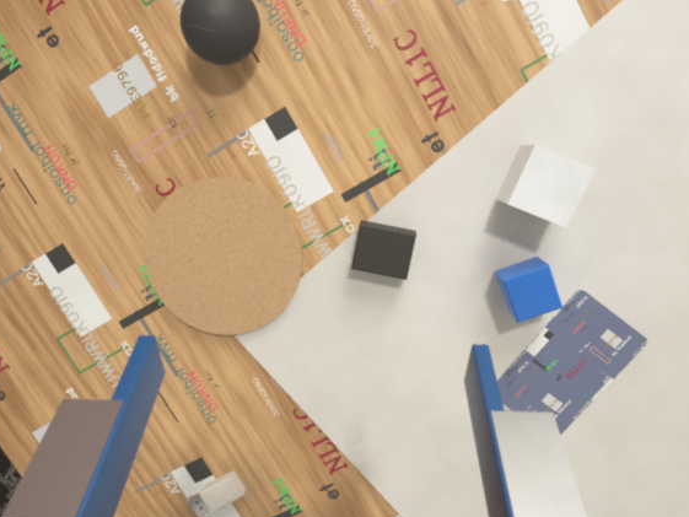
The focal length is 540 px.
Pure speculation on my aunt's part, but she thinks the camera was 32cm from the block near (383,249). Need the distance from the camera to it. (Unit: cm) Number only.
31.5
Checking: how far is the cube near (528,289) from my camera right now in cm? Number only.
30.3
